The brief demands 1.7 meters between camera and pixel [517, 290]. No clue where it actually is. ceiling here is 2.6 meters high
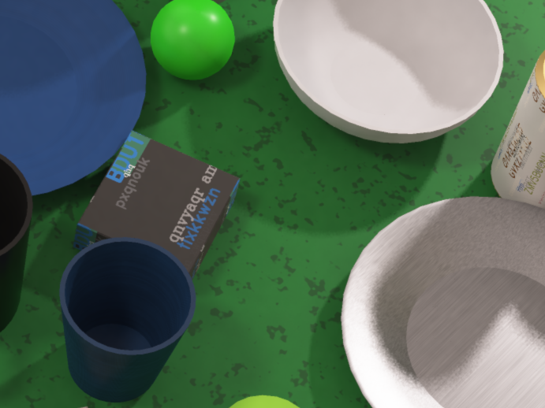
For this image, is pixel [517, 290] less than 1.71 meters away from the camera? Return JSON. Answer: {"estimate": true}
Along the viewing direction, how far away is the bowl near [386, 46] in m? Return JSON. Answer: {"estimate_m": 1.51}
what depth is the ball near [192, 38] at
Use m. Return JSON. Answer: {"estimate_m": 1.43}
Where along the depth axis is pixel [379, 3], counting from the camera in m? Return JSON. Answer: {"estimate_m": 1.52}
